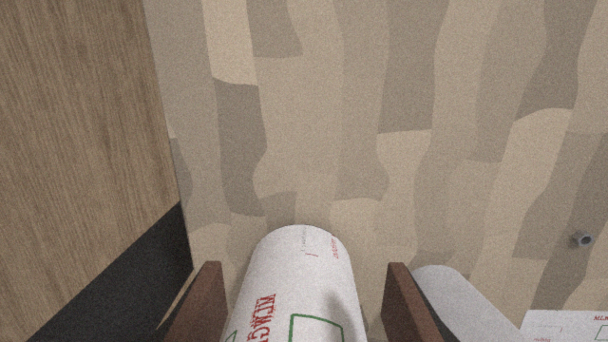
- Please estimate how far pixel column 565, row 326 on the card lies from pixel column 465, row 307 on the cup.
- Roughly 14 cm
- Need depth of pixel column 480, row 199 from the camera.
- Roughly 17.4 cm
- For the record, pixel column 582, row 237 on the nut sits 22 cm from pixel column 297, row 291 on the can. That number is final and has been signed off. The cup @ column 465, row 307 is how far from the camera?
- Roughly 16.4 cm
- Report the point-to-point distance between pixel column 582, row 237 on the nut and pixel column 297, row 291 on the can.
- 22 cm
